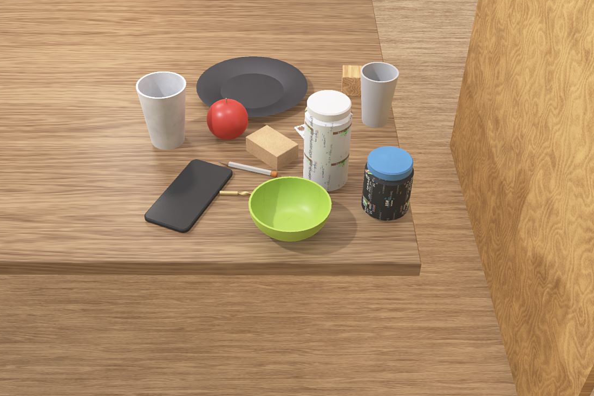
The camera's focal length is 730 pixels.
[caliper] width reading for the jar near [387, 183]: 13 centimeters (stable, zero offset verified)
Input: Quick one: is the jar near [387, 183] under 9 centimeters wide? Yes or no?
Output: no
